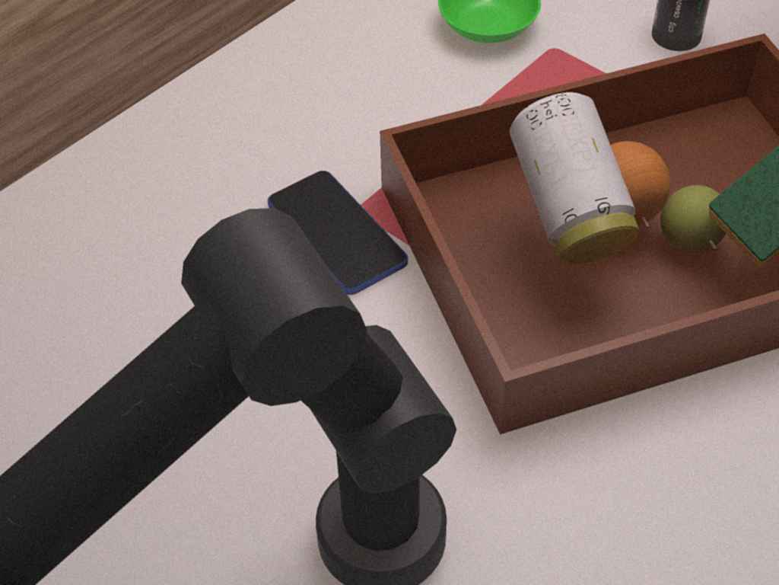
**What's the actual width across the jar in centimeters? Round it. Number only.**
8

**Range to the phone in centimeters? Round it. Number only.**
117

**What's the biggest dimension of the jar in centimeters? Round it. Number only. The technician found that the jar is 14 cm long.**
14

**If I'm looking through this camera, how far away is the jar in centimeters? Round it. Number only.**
101

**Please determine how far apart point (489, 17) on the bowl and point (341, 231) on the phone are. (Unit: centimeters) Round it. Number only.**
34

